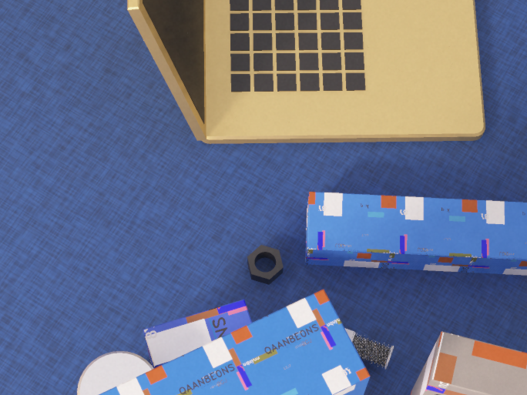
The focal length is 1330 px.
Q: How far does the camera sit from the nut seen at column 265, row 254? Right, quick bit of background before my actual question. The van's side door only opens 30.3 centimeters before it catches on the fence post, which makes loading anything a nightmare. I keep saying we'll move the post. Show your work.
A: True span ≈ 2.6 cm
Endpoints: (249, 268), (281, 260)
Span in the image = √((281 − 249)² + (268 − 260)²) = 33 px
Depth = focal length × true span ÷ span in the image = 1330 × 2.6 ÷ 33 = 104.8 cm
